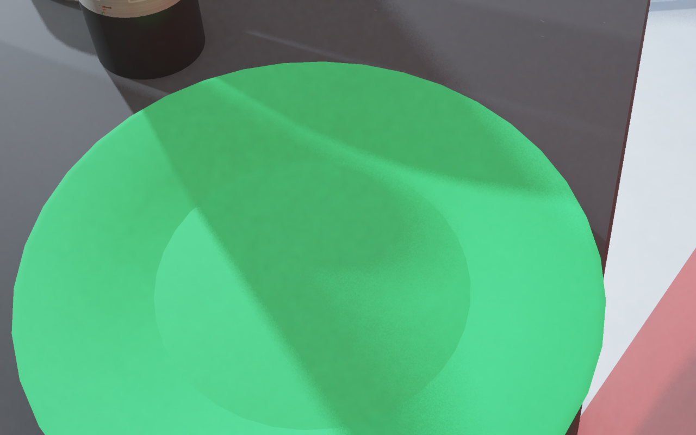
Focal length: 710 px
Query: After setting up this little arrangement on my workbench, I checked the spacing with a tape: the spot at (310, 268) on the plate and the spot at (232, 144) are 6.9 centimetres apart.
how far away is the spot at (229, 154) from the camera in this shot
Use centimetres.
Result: Depth: 30.1 centimetres.
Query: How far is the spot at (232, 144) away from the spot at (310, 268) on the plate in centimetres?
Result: It comes to 6.9 centimetres.
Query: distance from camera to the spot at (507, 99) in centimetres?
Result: 33.2 centimetres.
